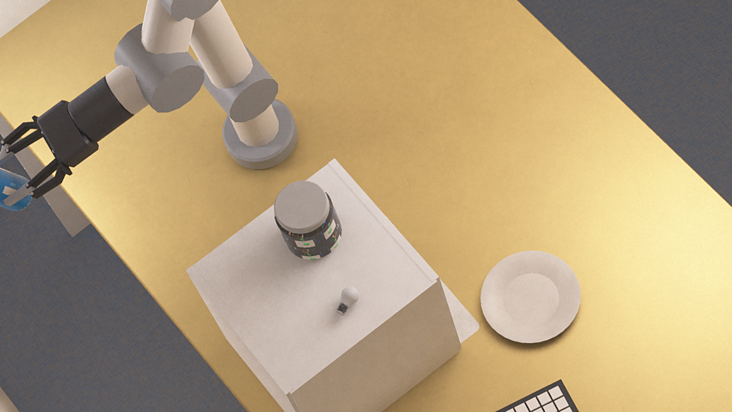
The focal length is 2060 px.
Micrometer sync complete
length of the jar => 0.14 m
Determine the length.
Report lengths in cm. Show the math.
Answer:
Real size = 14.0 cm (from the question)
There's nothing to calculate: the length is 14.0 cm.
